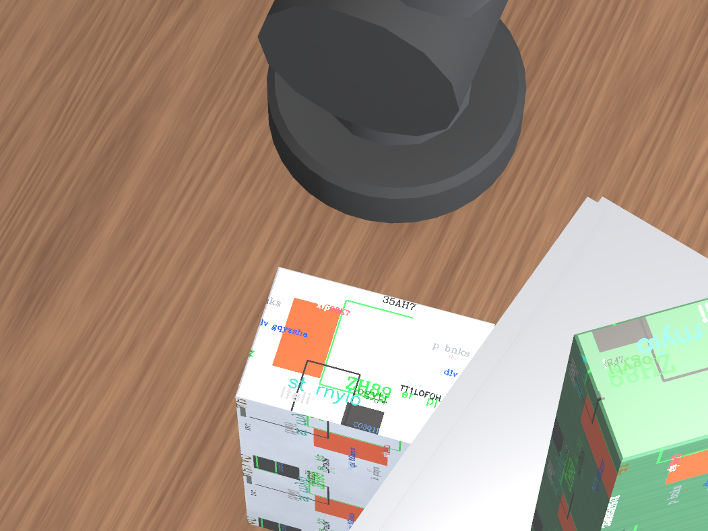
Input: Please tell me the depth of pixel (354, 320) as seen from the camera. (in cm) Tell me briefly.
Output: It's 102.7 cm away.
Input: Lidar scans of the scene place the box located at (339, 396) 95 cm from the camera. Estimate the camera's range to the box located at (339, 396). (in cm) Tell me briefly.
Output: I'll go with the given 95 cm.
